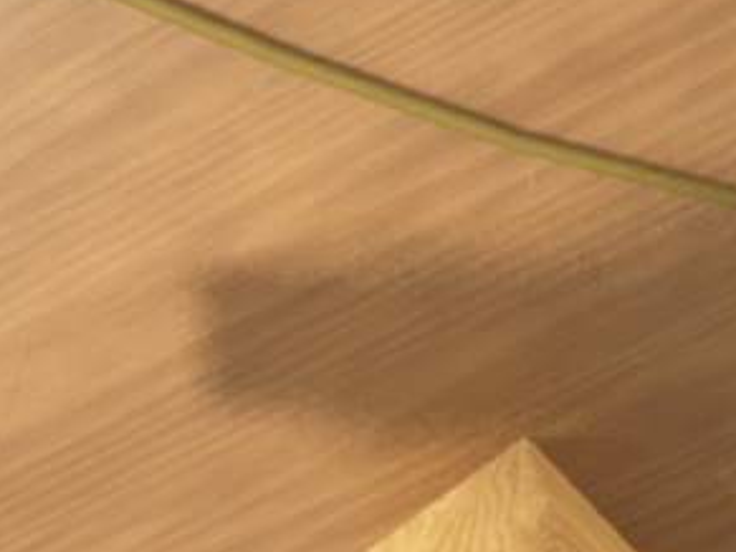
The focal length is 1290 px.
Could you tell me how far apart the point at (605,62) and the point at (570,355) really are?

Approx. 5.2 centimeters

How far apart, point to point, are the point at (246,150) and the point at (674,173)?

Approx. 6.8 centimeters

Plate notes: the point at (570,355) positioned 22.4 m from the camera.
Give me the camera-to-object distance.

Roughly 22.4 centimeters. The 22.4 m figure must have the wrong number or unit.

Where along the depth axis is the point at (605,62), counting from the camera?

Approx. 20.1 centimeters

